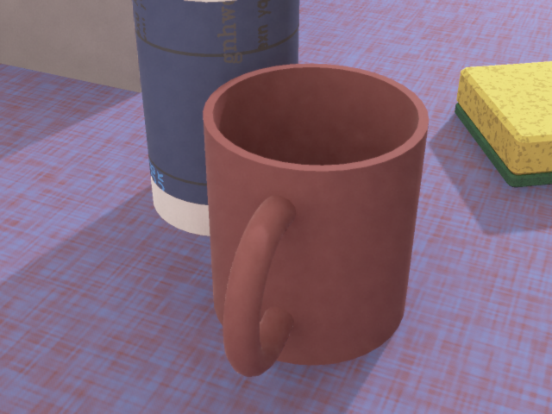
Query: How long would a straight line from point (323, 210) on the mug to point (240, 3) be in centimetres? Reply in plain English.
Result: That's roughly 8.3 centimetres.
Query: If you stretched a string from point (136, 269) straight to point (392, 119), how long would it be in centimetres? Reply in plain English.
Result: Just about 11.1 centimetres.
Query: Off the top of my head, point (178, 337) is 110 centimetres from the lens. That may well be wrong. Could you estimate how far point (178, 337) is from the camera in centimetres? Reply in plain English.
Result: Estimated at 26.9 centimetres.
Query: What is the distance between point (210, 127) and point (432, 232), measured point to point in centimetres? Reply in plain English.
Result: The distance is about 12.2 centimetres.
